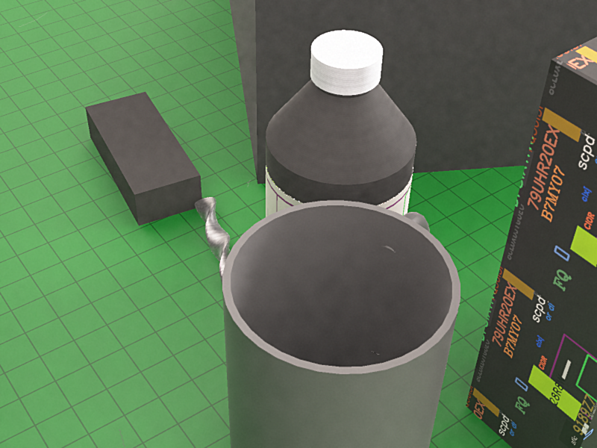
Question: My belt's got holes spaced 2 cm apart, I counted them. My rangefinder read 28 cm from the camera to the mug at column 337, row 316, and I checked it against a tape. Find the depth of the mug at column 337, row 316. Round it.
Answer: No need to estimate: it's 28 cm.

